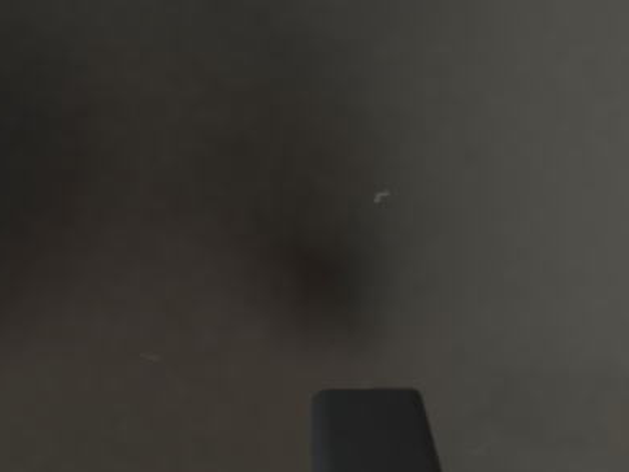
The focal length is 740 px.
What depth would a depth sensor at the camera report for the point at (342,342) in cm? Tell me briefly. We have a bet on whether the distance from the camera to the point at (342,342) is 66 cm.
Estimated at 9.2 cm.
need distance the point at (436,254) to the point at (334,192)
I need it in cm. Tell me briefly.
Around 1.5 cm.
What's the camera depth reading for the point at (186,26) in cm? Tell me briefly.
Somewhere near 7.2 cm.
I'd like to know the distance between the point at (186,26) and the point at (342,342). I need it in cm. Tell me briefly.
The distance is about 4.3 cm.
